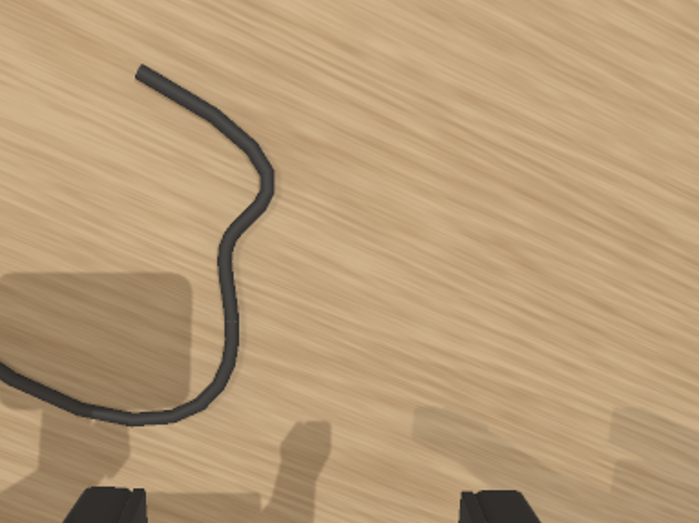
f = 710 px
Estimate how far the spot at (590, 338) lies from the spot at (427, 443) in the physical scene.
7 cm
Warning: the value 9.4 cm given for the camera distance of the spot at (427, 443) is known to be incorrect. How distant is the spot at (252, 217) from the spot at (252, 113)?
3.4 cm
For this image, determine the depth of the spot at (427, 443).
26.3 cm
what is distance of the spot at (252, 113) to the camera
23.7 cm
